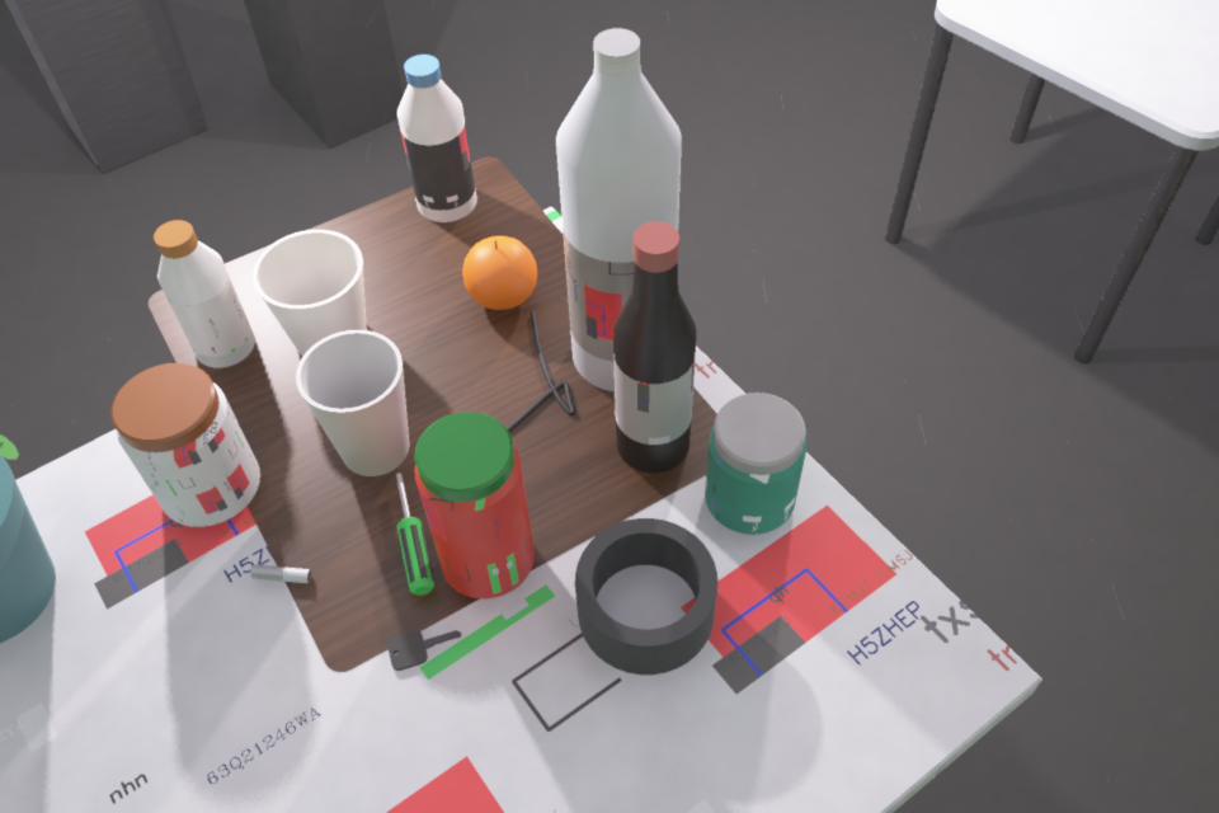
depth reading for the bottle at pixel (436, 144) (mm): 986
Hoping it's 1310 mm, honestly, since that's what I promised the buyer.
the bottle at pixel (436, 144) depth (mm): 986
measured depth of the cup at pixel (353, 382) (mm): 877
